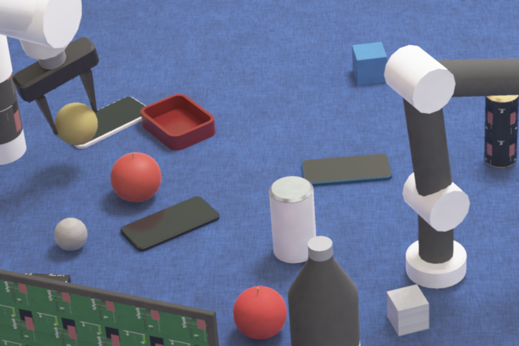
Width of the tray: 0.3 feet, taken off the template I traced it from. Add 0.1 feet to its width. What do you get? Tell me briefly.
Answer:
That comes to 0.4 feet.
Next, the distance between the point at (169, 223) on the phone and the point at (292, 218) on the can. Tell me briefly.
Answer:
It comes to 0.7 feet.
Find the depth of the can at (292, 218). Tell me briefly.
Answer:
It's 6.8 feet away.
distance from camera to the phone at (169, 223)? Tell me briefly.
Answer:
Depth: 7.2 feet.
